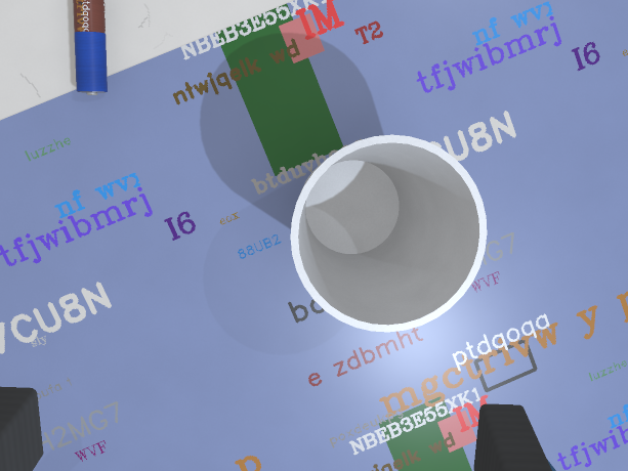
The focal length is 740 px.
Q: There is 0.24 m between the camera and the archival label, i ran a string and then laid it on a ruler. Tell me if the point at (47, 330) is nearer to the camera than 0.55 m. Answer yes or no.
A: Yes.
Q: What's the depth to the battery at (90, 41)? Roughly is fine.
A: 0.34 m.
